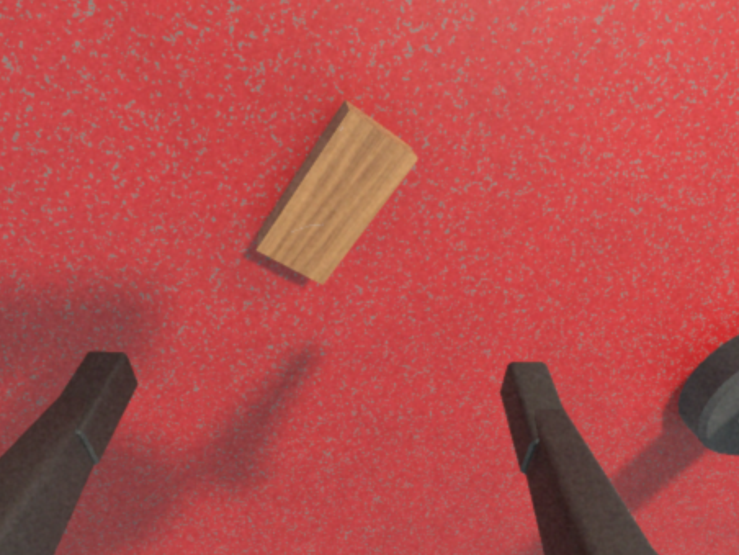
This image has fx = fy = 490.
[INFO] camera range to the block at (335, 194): 0.174 meters.
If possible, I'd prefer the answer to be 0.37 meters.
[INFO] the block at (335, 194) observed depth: 0.174 meters.
